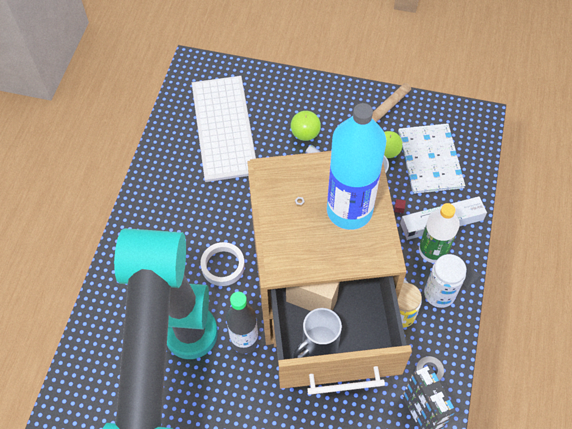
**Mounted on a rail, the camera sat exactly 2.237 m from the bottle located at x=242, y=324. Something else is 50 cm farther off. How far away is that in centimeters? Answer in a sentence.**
That comes to 273.7 cm.

